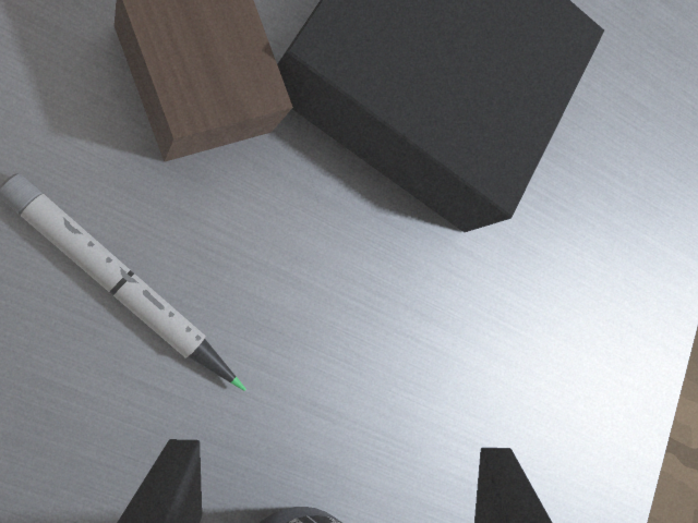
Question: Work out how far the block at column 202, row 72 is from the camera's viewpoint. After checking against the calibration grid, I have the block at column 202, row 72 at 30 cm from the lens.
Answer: In camera coordinates, the block at column 202, row 72 has a depth of 30 cm.

